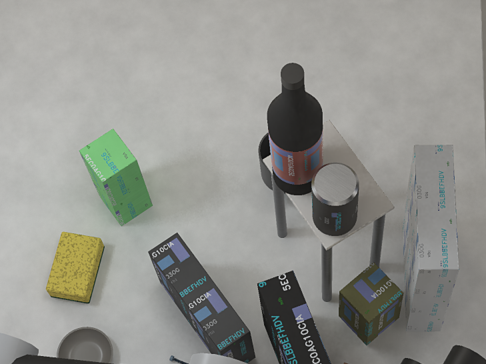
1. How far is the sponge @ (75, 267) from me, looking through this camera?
~2.01 m
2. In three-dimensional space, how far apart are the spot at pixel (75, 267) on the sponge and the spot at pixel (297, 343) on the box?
~0.46 m
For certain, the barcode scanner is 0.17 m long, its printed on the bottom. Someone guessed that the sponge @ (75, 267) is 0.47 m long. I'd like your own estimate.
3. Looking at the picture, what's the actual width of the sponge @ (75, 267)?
~0.08 m
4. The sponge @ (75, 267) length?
~0.11 m
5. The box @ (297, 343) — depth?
~1.76 m
